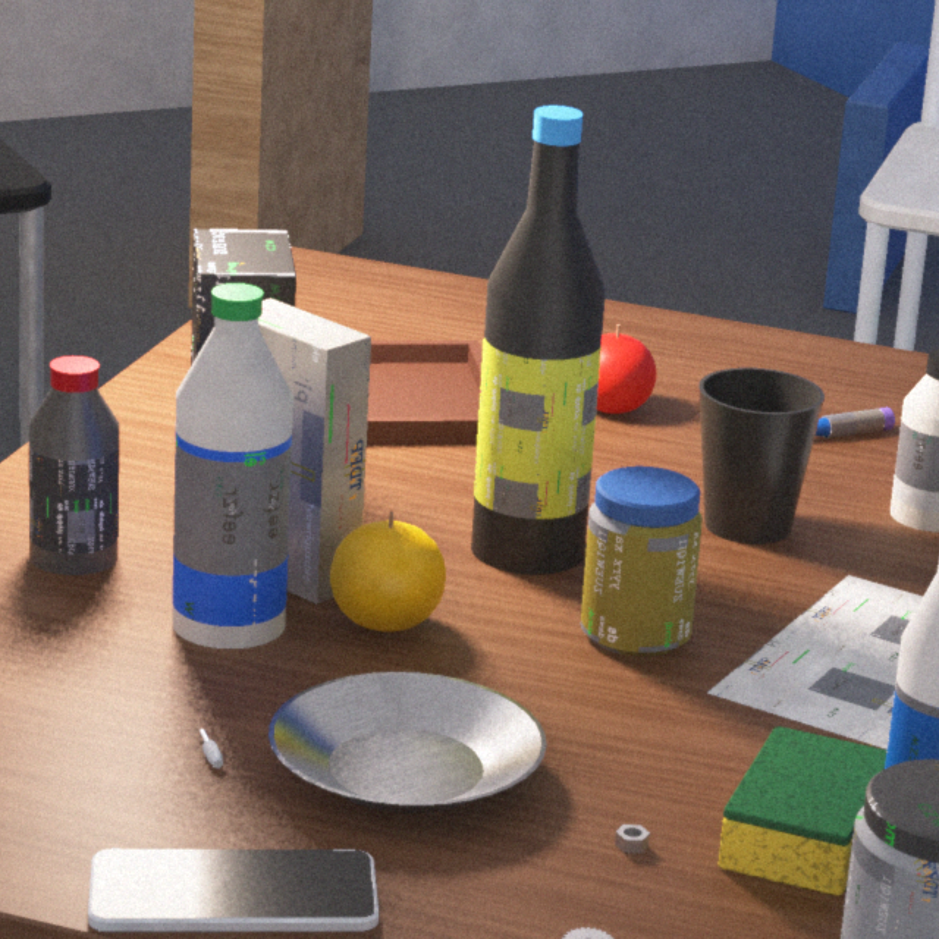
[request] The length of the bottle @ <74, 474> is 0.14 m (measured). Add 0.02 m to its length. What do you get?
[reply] 0.16 m
